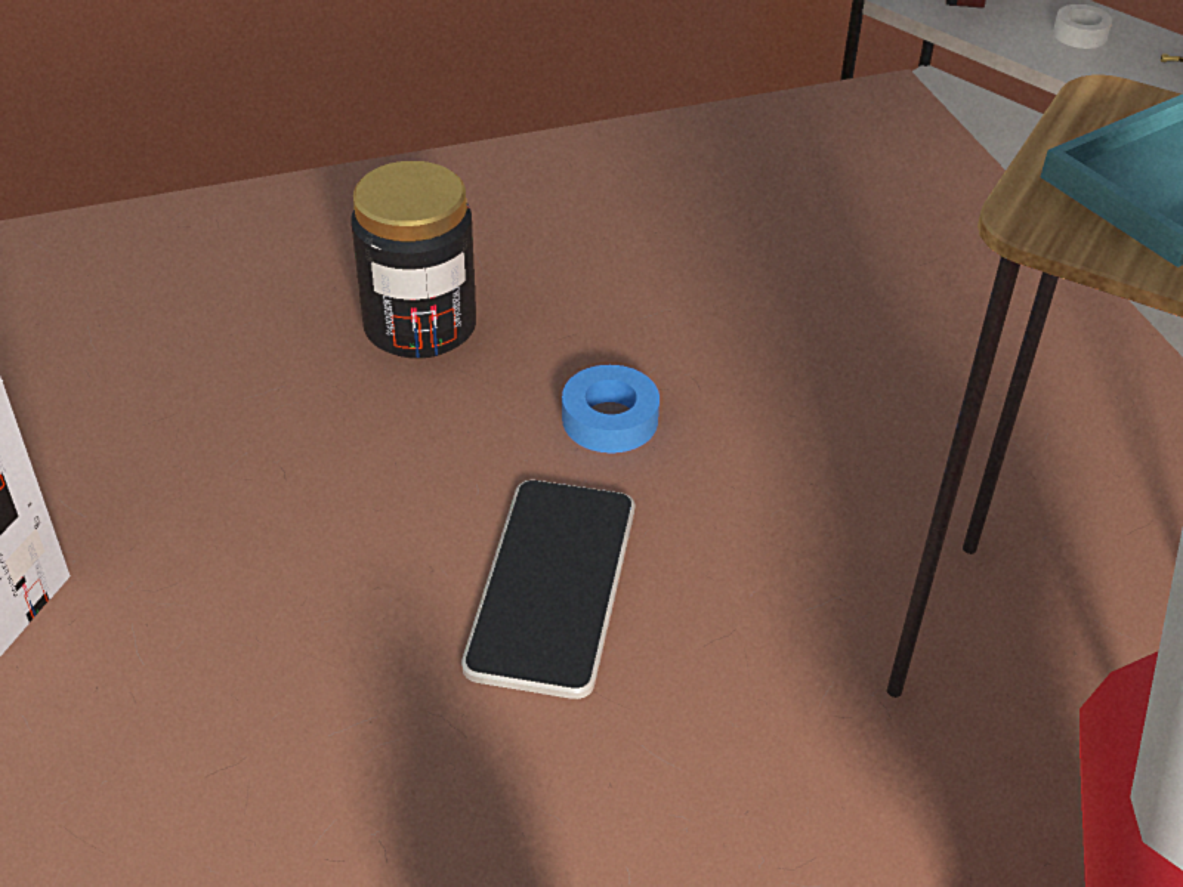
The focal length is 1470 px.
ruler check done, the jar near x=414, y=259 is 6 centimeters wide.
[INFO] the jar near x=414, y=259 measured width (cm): 6
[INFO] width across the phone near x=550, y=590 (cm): 6
